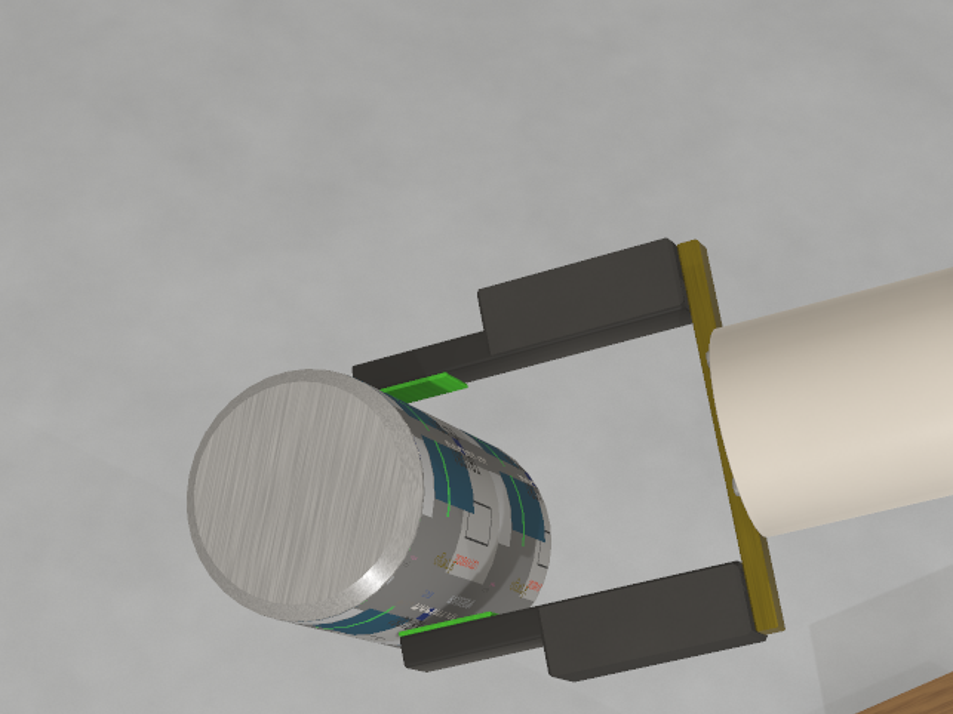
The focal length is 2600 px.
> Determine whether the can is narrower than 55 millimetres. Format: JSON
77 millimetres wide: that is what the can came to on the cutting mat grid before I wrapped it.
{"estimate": false}
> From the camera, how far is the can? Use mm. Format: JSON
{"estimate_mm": 803}
